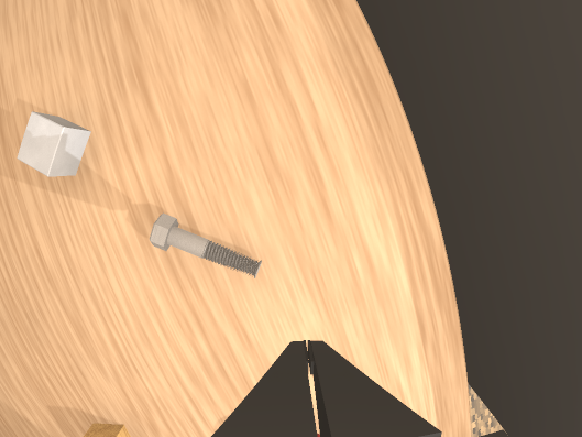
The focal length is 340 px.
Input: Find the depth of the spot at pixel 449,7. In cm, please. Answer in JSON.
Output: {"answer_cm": 25.6}
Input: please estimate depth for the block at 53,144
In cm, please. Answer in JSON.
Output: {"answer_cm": 21.4}
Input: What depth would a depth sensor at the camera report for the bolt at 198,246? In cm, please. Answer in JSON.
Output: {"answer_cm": 24.9}
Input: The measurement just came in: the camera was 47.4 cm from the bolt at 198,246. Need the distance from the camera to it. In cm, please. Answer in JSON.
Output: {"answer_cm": 47.4}
